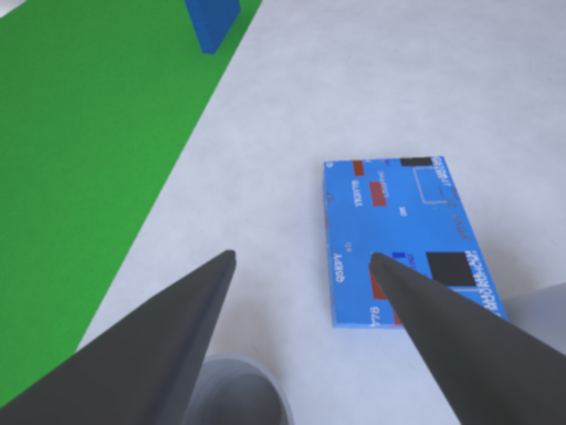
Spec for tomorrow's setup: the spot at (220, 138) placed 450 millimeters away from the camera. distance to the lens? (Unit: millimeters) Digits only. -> 361
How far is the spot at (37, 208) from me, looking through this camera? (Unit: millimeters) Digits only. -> 1536
